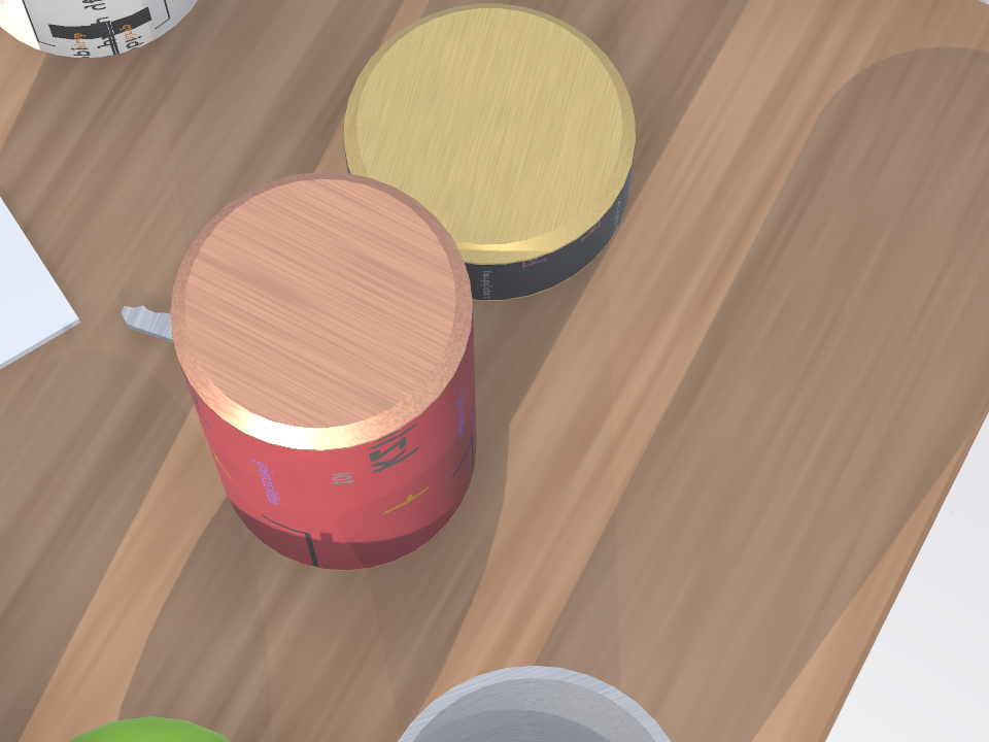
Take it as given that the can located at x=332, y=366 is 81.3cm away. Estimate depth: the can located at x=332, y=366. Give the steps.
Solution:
Depth ≈ 81.3 cm (given)
No estimate is needed, so the answer is 81.3 cm.
